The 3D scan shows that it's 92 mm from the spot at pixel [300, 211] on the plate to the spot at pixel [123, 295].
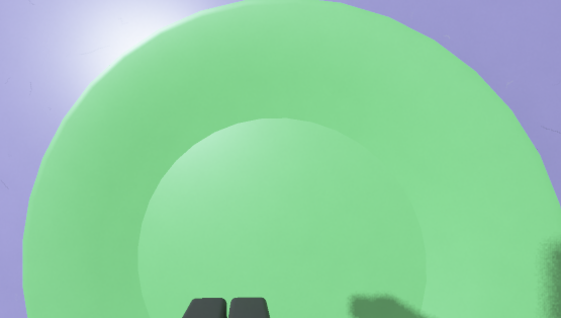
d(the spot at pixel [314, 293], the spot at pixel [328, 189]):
46 mm
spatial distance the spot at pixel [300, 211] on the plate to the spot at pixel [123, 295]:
92 mm
